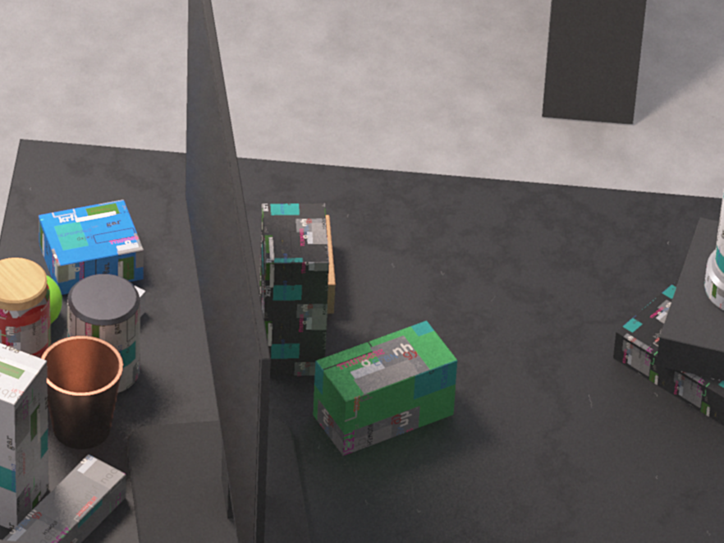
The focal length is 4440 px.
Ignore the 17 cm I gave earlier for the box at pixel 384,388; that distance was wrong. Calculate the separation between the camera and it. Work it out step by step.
Physical size ≈ 15.7 cm
Edge pixels: (314, 414), (456, 361)
Size in pixels = √((456 − 314)² + (414 − 361)²) = 152 px
Depth = focal length × physical size / size in pixels = 4440 × 15.7 / 152 = 458.6 cm
